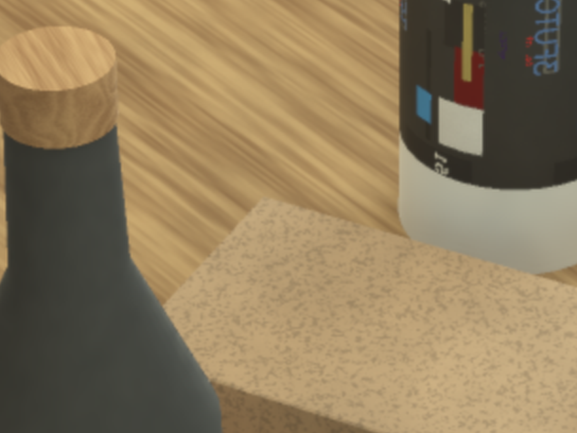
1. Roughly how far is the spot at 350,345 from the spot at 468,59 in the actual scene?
11.6 cm.
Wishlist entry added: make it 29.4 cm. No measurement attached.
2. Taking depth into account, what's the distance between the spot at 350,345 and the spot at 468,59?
11.6 cm.
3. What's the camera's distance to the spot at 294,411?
113 cm.
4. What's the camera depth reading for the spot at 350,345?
115.7 cm.
